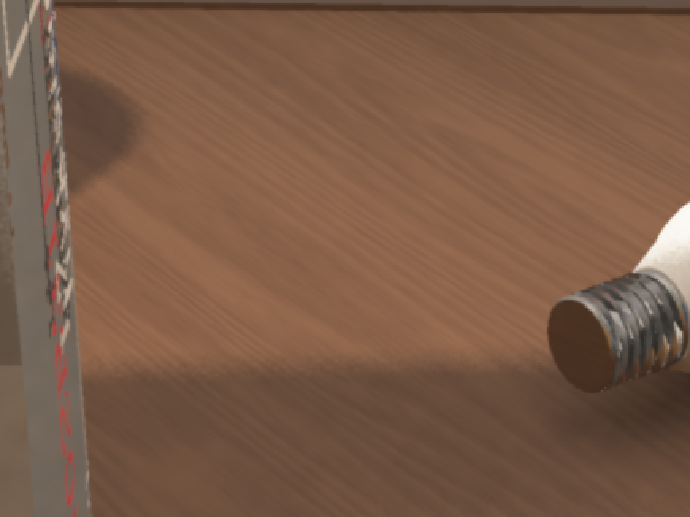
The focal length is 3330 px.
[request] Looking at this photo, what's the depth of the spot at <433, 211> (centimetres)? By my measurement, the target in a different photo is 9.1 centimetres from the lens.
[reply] The camera is separated from the spot at <433, 211> by 52.6 centimetres.
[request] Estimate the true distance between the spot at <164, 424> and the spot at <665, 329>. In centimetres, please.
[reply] The straight-line distance between the spot at <164, 424> and the spot at <665, 329> is 7 centimetres.
